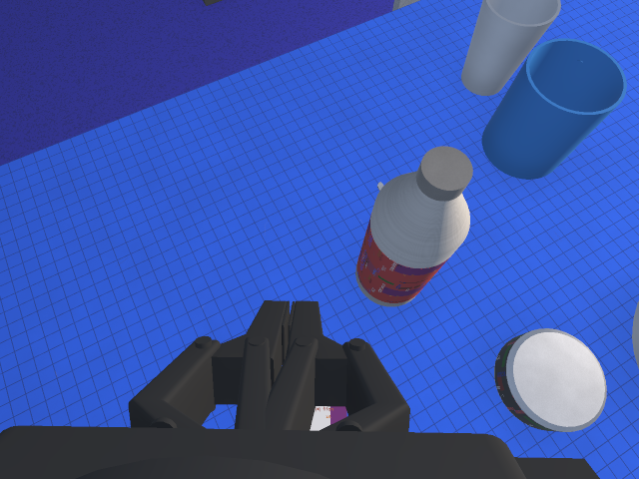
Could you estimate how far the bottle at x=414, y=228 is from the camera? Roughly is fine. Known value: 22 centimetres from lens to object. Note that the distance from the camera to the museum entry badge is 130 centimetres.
22 centimetres
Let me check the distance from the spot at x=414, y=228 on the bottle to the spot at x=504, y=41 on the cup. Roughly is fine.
23 centimetres
